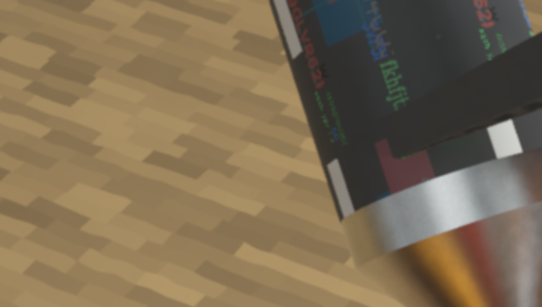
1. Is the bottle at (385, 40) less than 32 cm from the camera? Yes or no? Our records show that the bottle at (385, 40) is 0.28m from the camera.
yes
